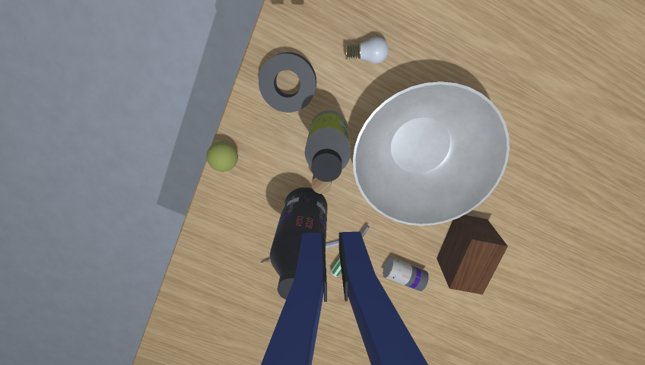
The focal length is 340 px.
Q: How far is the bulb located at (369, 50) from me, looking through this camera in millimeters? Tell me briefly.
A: 388 mm.
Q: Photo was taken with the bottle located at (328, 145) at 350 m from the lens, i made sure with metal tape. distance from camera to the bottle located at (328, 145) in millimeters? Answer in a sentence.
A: About 346 mm, going by the photo. Is 350 m a typo?
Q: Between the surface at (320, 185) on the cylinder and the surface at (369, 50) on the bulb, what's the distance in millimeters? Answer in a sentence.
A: They're about 171 mm apart.
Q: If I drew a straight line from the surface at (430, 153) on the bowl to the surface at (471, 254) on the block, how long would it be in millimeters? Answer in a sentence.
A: That's roughly 141 mm.
